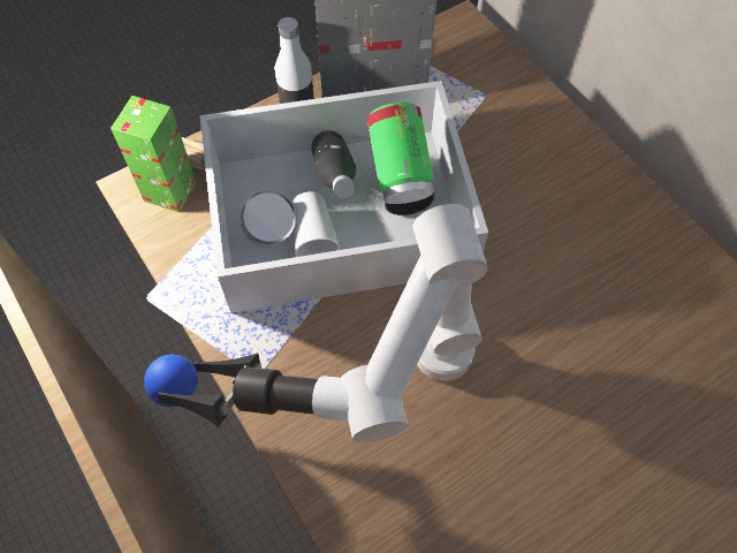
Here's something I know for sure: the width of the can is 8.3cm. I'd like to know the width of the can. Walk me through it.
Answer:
Physical size: about 8.3 cm, as given
Answer: 8.3 cm
